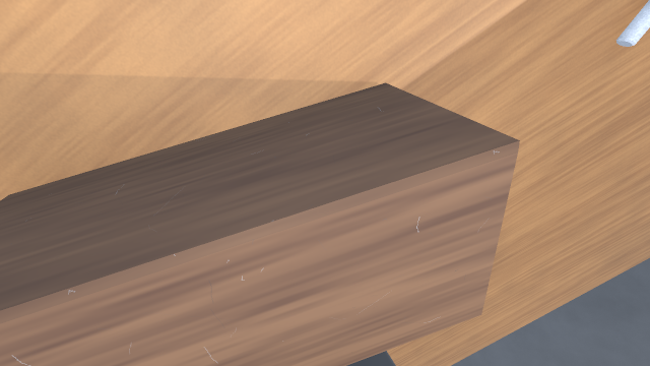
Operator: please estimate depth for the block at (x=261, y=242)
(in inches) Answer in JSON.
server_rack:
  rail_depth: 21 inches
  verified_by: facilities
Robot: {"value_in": 1.7}
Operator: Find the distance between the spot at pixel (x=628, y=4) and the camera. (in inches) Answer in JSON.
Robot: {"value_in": 4}
